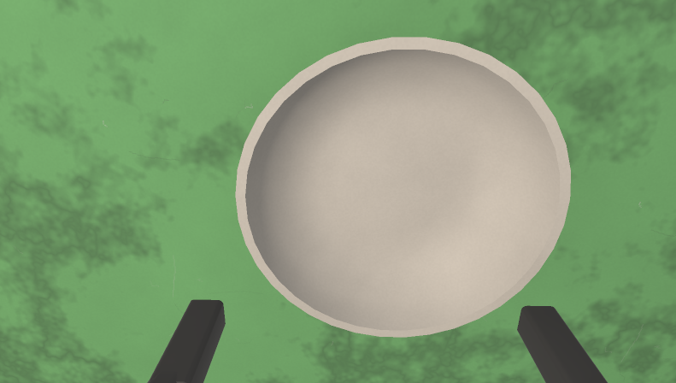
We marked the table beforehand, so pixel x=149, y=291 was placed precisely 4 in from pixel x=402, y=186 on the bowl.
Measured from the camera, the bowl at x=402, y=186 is 5 in away.
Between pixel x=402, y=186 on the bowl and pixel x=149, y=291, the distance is 4 in.
